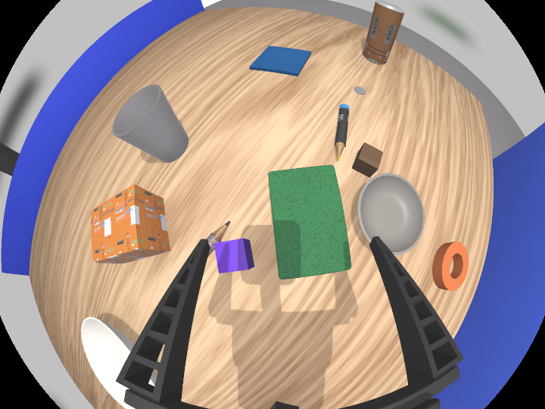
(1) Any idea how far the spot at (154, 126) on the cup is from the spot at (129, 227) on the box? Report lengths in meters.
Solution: 0.108 metres
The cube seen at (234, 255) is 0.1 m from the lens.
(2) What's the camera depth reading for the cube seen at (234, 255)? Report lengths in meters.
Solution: 0.1 metres
